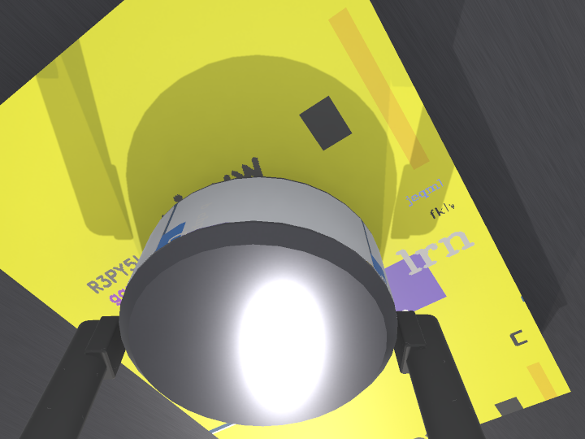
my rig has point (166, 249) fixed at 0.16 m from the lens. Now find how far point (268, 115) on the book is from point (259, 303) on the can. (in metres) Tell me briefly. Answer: 0.074 m
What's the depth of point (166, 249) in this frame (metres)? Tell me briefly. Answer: From what you told me, 0.16 m.
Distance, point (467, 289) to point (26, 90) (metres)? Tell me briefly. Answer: 0.218 m
